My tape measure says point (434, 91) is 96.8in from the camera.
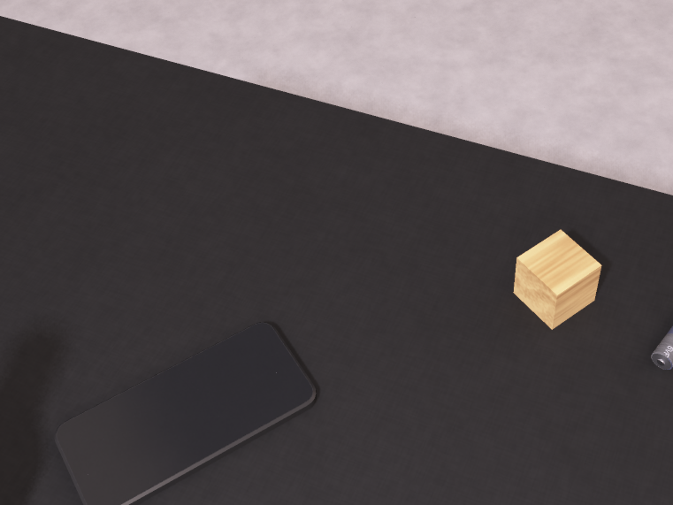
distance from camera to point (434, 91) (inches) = 96.8
